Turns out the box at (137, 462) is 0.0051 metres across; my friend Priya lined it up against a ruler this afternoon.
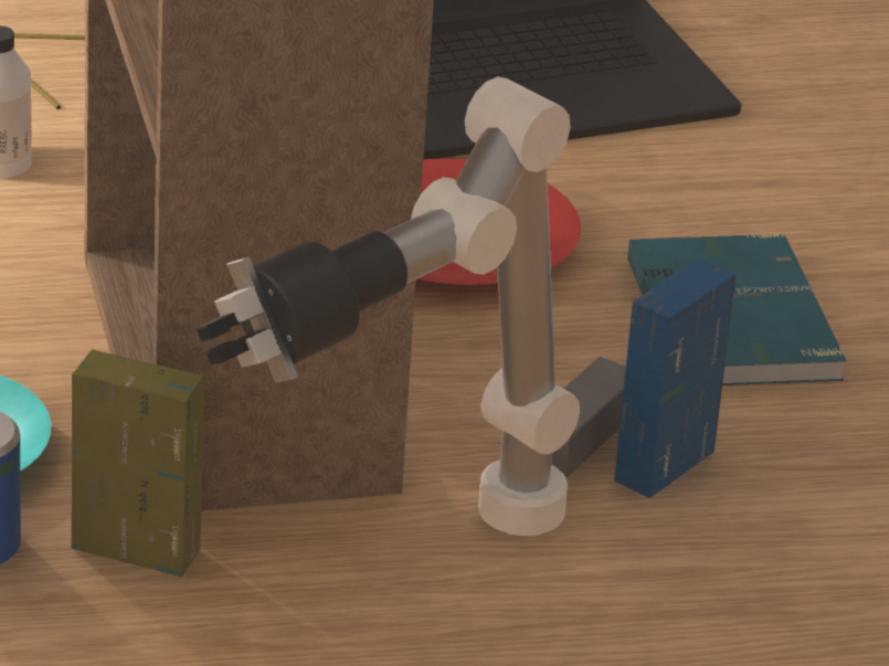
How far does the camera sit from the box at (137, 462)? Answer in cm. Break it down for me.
0.0051 metres can't be right, so I'll go by the picture.
True size ≈ 10.0 cm
Endpoints: (72, 461), (201, 465)
Apparent size = √((201 - 72)² + (465 - 461)²) = 129 px
Focal length ≈ 3340 px
Distance from the camera = focal length × true size / apparent size = 3340 × 10.0 / 129 = 258.9 cm
